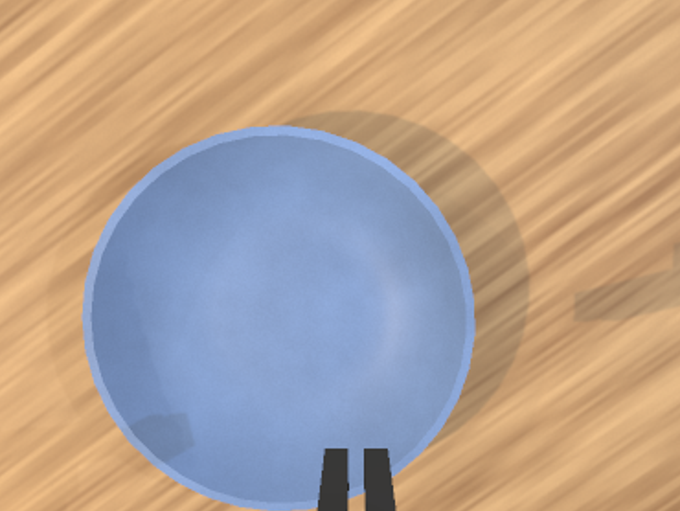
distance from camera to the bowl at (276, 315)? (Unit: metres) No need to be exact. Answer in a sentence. The bowl at (276, 315) sits 0.24 m from the camera.
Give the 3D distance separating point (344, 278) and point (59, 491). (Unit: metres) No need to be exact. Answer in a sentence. The direct distance between point (344, 278) and point (59, 491) works out to 0.14 m.
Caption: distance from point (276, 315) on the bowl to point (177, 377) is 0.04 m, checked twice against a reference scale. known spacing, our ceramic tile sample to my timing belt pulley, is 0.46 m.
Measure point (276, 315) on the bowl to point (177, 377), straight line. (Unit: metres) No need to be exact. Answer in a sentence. Taking depth into account, point (276, 315) on the bowl and point (177, 377) are 0.04 m apart.
